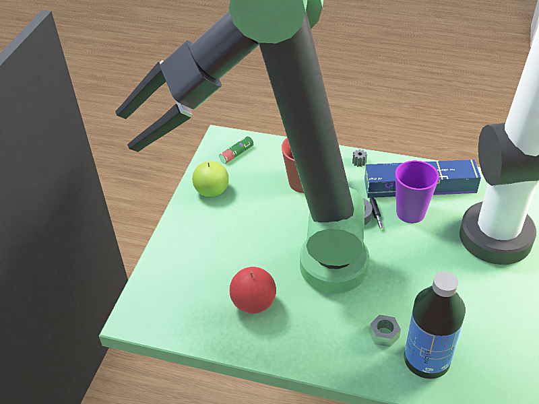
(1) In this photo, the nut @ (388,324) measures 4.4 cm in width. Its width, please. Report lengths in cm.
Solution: 4.4 cm
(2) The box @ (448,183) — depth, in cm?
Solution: 120 cm
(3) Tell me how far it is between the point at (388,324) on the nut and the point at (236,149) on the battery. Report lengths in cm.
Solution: 45.5 cm
